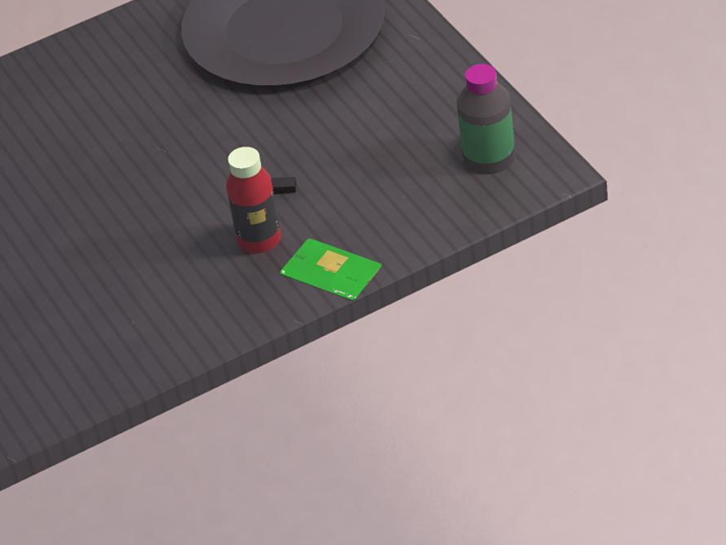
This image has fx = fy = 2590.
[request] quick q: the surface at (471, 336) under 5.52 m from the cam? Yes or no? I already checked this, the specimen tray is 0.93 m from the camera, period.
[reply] yes
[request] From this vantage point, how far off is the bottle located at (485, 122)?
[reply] 2.54 m
